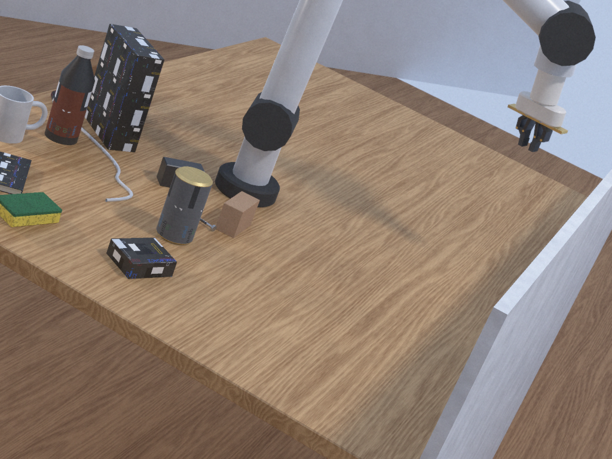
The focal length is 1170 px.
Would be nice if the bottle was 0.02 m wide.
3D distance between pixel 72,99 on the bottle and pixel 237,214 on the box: 0.38 m
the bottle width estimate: 0.06 m
